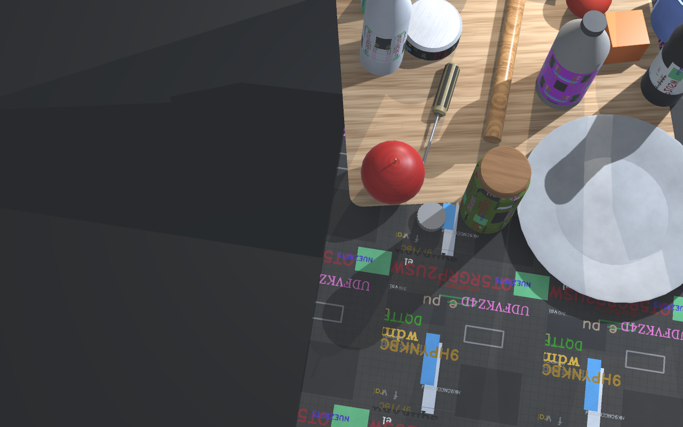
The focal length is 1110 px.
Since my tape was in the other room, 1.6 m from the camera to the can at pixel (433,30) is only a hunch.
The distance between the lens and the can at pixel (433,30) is 1.52 m.
